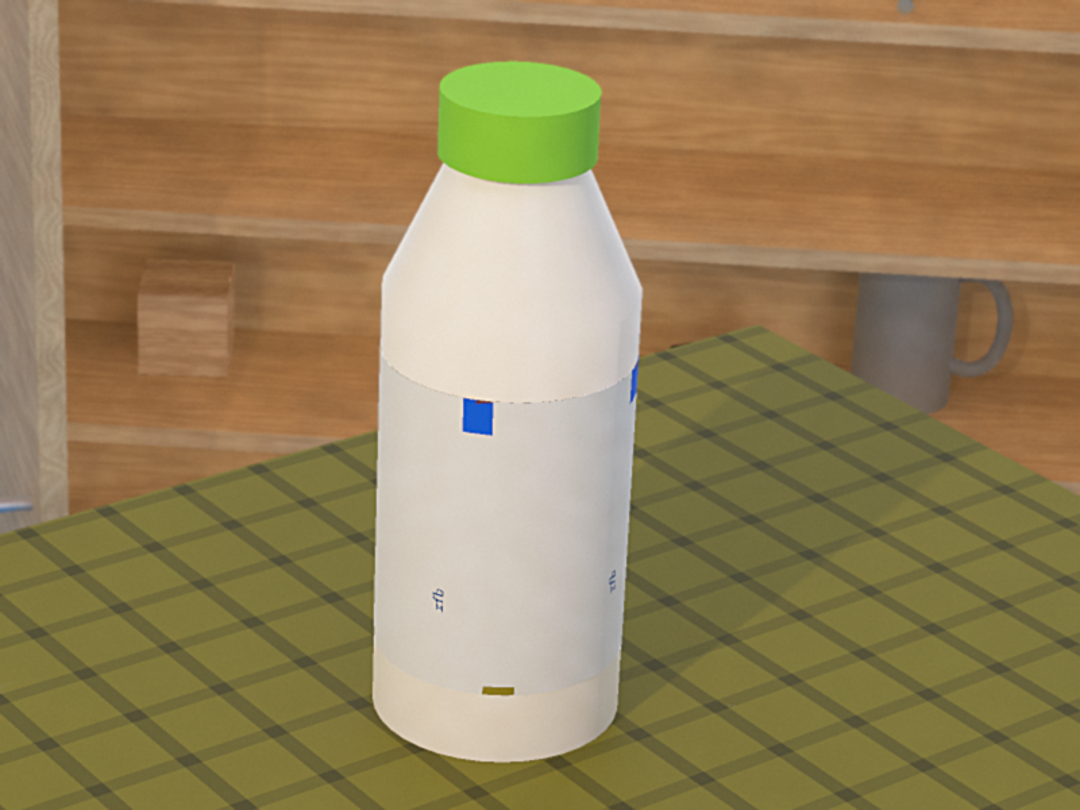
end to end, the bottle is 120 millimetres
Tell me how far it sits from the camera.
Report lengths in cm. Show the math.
Physical size: about 12.0 cm (given)
Opposite edges: (495, 760), (519, 62)
Size in pixels = sqrt((519 - 495)^2 + (760 - 62)^2) = 698 px
Focal length: about 3310 px
Distance = focal length * physical size / size in pixels = 3310 * 12.0 / 698 = 56.9 cm
